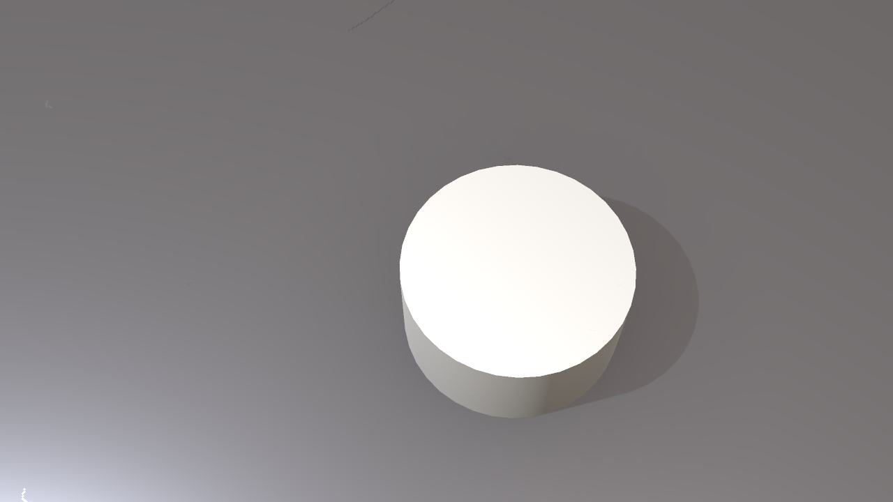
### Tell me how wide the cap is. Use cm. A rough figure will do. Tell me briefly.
Around 5 centimeters, I'd say.

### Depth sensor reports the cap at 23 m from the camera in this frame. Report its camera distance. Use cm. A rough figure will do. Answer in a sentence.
It looks closer to 23 centimeters, so I'd double-check that 23 m.

